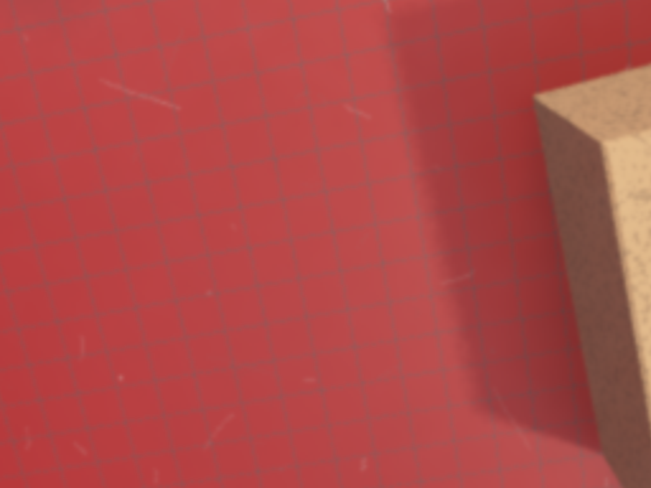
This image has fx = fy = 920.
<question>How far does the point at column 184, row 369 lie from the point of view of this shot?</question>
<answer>9.1 inches</answer>
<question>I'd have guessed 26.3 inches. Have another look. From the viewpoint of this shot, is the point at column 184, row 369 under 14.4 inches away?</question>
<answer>yep</answer>
